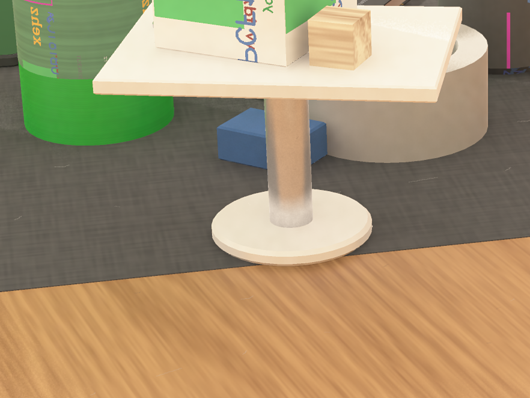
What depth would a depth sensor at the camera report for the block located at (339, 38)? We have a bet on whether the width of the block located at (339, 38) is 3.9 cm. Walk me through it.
Actual span ≈ 3.0 cm
Opposite edges: (308, 39), (370, 37)
Span in pixels = √((370 − 308)² + (39 − 37)²) = 62 px
Focal length ≈ 2040 px
Depth = focal length × actual span ÷ span in pixels = 2040 × 3.0 ÷ 62 = 98.7 cm
